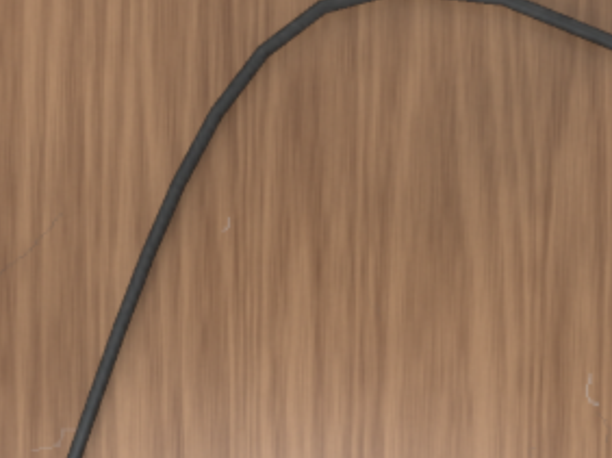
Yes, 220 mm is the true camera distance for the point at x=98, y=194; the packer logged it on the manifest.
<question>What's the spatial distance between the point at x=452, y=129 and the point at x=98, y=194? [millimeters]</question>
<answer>67 mm</answer>
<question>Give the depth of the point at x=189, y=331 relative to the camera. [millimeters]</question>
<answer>219 mm</answer>
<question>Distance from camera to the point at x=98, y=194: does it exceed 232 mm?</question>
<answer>nope</answer>
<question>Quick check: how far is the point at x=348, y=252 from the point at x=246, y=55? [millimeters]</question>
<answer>41 mm</answer>
